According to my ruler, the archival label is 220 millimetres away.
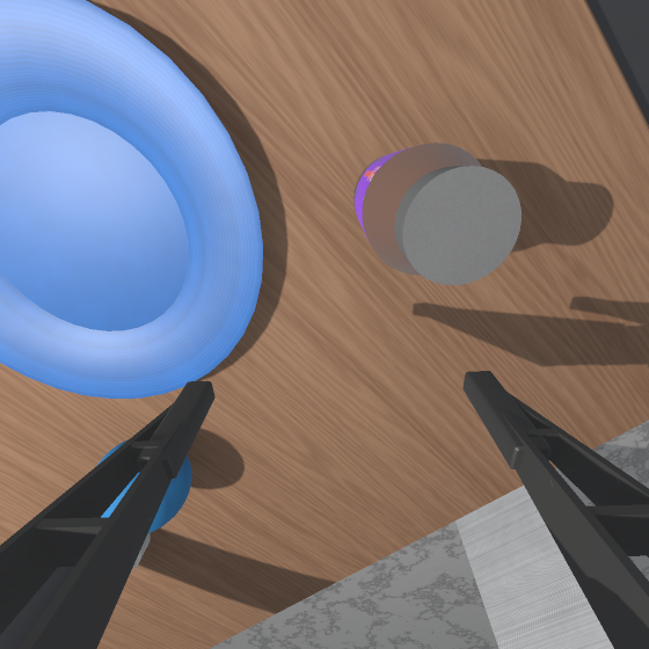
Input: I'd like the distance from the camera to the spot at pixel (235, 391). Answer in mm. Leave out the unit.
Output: 249
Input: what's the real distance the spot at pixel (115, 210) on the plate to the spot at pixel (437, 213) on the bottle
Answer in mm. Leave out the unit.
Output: 188
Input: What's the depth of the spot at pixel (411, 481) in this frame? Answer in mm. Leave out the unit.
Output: 282
